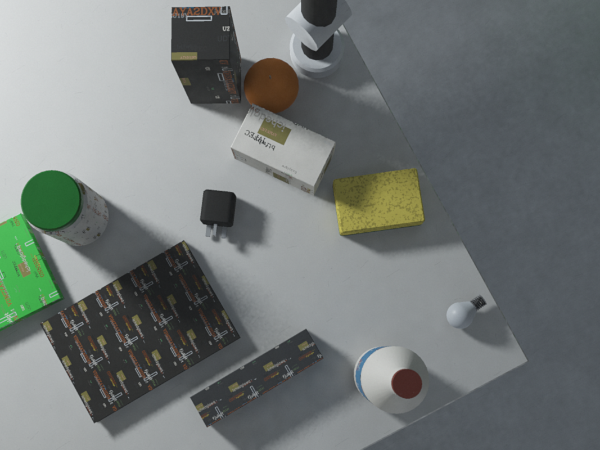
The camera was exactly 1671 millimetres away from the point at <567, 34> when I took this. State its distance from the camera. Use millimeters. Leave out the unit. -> 1671
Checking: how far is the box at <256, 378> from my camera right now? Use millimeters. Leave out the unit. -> 1006
